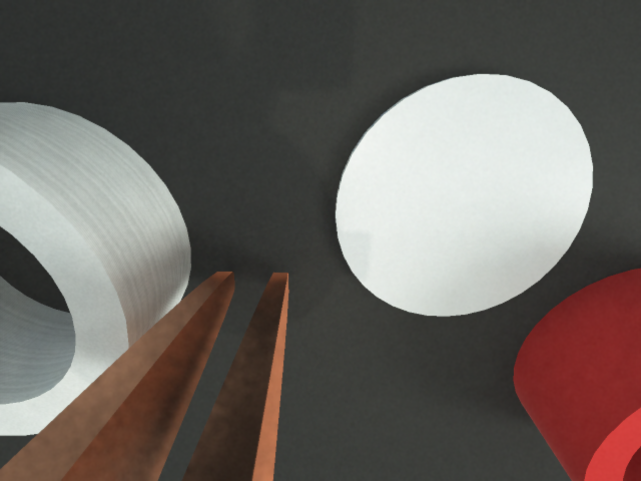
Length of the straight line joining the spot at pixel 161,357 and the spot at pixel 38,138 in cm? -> 7 cm
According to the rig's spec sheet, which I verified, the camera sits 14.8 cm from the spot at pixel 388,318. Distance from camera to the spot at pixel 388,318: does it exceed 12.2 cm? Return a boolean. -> true
